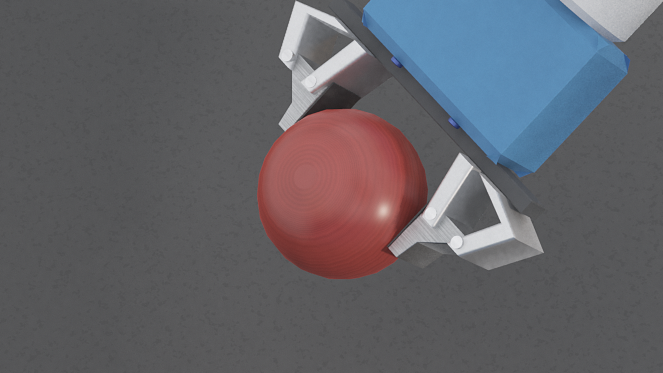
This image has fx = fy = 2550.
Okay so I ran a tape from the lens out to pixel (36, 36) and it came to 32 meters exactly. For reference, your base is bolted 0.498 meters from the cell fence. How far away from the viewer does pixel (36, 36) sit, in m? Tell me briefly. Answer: 32 meters can't be right. It looks like about 1.096 meters.
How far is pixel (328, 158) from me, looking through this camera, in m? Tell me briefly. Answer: That's 0.893 meters.
